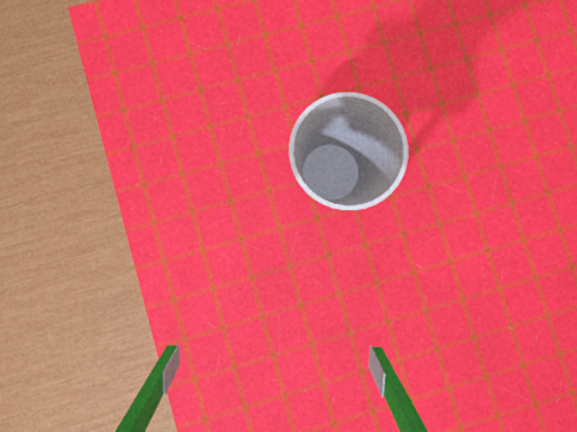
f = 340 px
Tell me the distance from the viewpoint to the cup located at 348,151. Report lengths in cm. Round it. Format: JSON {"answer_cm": 30}
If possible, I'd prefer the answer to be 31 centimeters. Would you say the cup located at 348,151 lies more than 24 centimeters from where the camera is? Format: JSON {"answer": true}
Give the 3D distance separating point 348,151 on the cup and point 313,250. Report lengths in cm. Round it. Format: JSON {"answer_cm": 9}
